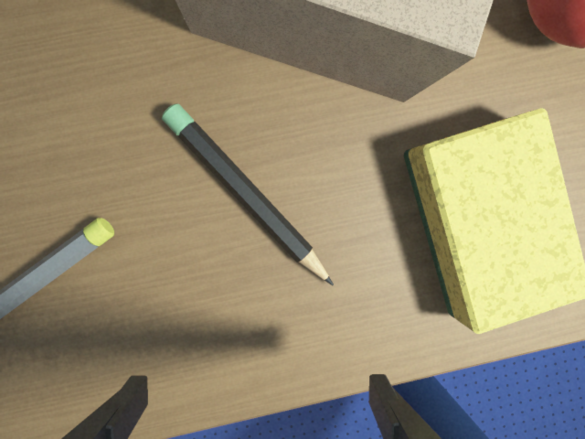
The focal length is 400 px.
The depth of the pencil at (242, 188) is 18.5 cm.
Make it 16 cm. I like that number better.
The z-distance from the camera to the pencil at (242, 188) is 18.5 cm.
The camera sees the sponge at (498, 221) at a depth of 17.6 cm.
